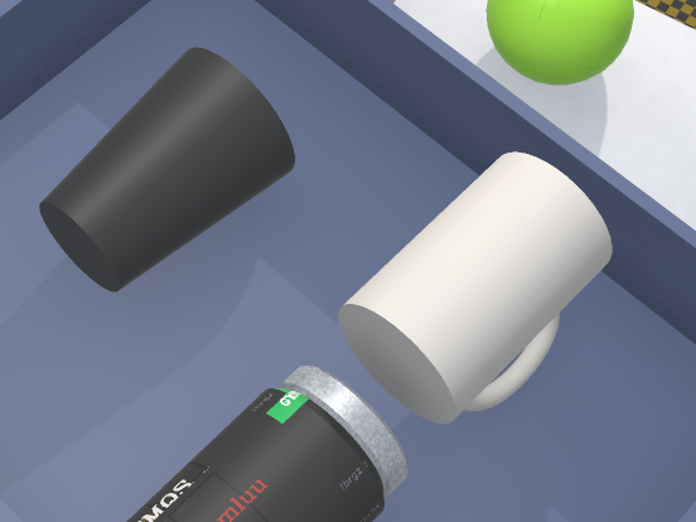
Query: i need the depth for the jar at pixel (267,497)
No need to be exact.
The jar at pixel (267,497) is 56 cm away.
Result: 56 cm.
